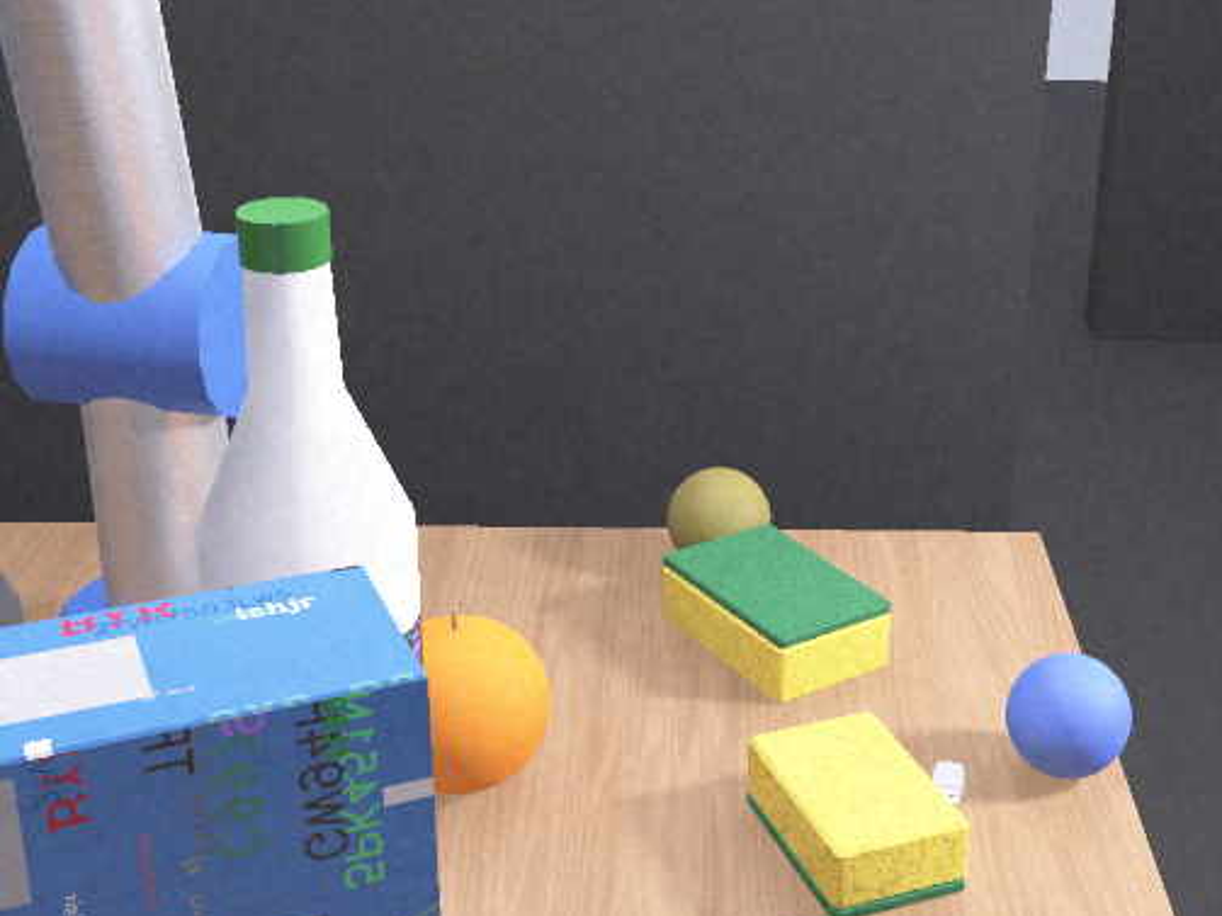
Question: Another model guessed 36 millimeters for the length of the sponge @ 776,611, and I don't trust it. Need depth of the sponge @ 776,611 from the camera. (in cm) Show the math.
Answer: Actual size ≈ 11.7 cm
Edge pixels: (681, 550), (865, 672)
Size in the image = √((865 - 681)² + (672 - 550)²) = 221 px
Focal length ≈ 1920 px
Depth = focal length · actual size / size in the image = 1920 · 11.7 / 221 = 101.6 cm
